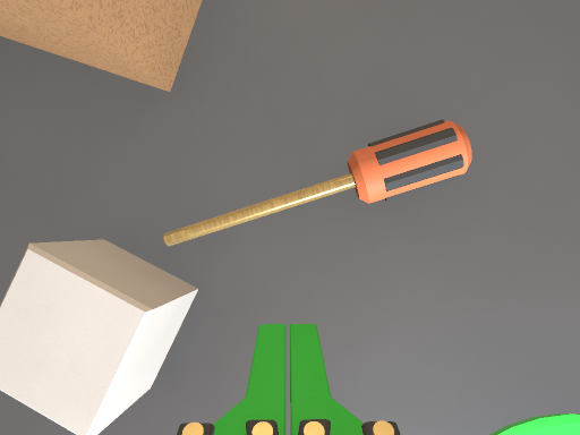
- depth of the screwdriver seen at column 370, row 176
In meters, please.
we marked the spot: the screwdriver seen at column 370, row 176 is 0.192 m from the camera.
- 0.192 m
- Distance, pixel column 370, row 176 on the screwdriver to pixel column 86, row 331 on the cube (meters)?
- 0.141 m
